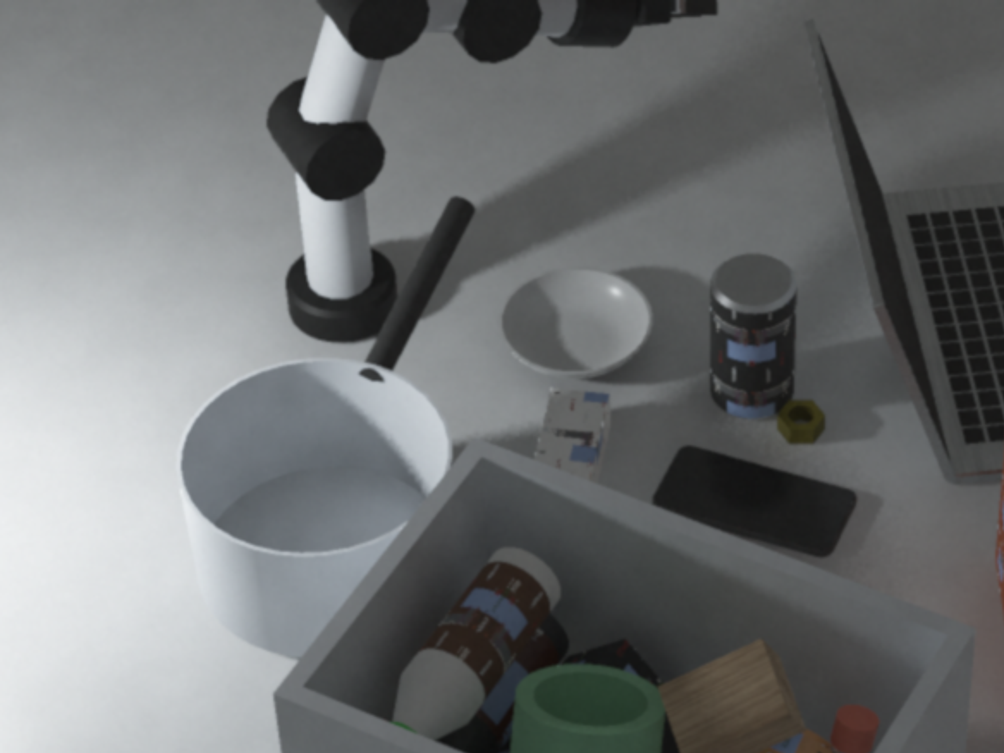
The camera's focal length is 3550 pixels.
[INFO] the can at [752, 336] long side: 0.13 metres.
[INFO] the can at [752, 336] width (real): 0.06 metres.
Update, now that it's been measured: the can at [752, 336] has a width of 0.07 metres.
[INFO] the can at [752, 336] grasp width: 0.07 metres.
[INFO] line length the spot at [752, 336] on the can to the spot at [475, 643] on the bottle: 0.48 metres.
